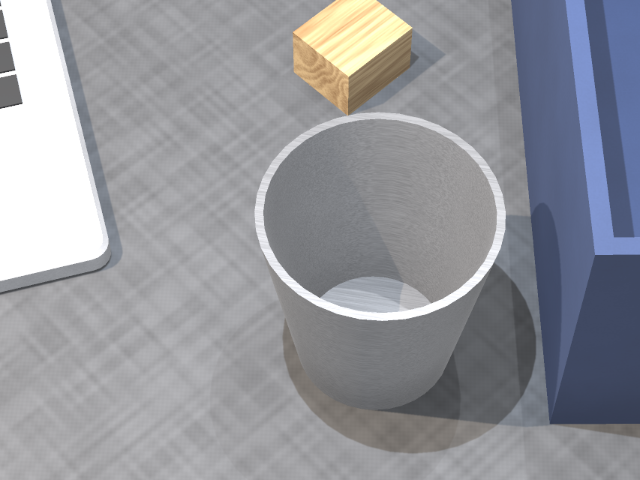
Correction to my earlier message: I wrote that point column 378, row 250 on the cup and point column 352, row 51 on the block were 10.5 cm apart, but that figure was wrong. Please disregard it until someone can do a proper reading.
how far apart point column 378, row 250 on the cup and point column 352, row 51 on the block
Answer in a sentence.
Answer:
The straight-line distance between point column 378, row 250 on the cup and point column 352, row 51 on the block is 9.6 cm.
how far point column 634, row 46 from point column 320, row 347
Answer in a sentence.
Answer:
As the crow flies, point column 634, row 46 to point column 320, row 347 is 23 cm.
